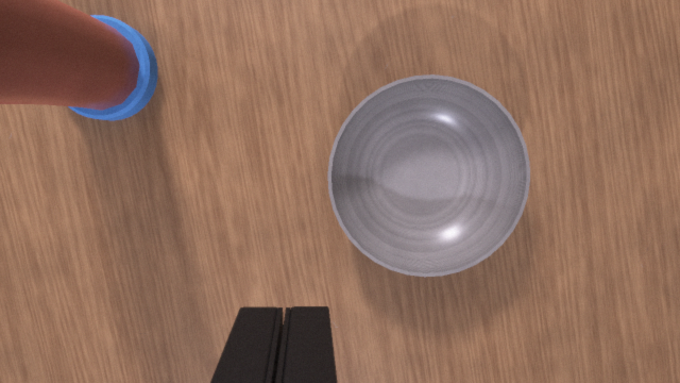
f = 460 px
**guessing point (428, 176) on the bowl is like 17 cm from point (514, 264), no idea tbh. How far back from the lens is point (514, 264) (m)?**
0.428

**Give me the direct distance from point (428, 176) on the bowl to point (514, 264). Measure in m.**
0.117

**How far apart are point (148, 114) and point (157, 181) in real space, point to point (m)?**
0.062

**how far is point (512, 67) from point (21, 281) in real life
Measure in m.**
0.502

